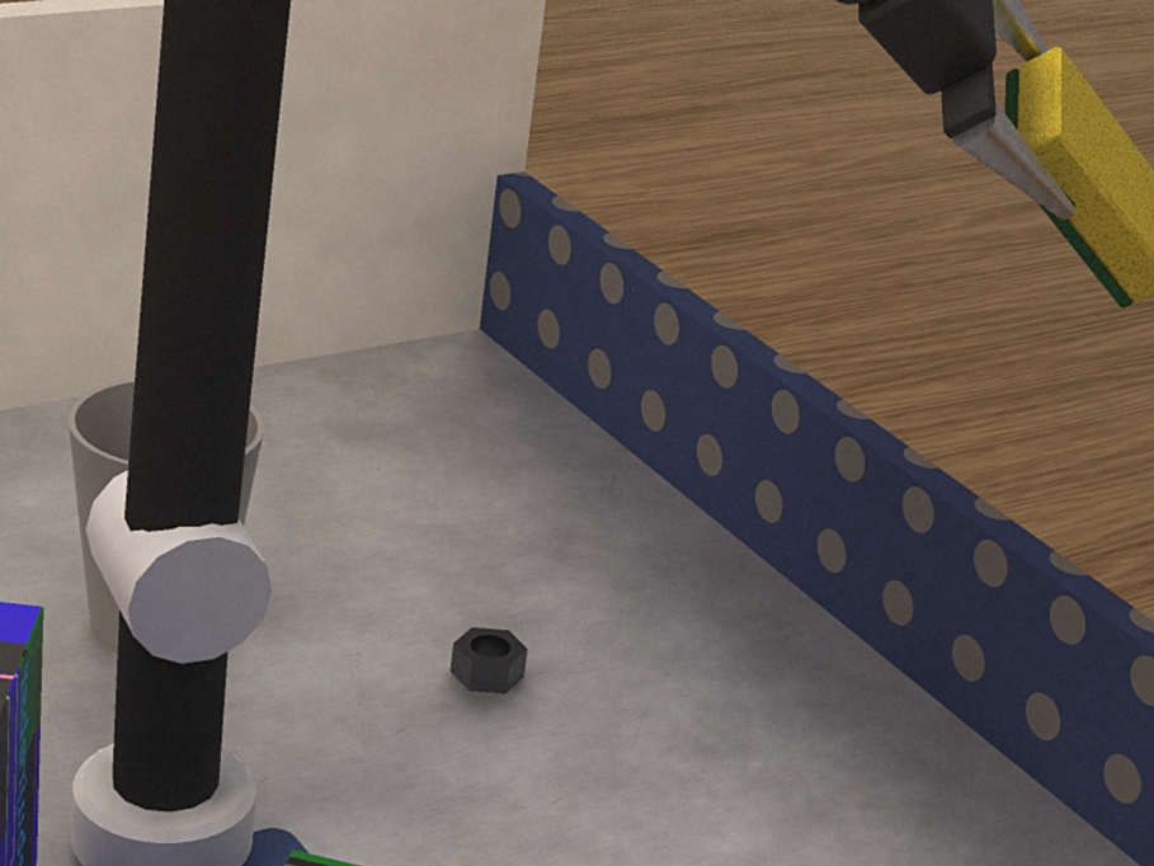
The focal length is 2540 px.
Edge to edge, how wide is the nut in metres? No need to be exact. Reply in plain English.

Probably around 0.04 m.

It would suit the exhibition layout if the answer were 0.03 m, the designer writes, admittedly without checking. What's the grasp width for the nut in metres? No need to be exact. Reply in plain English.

Somewhere near 0.04 m.

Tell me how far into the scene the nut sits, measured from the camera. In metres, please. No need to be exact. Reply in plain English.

It's about 1.24 m away.

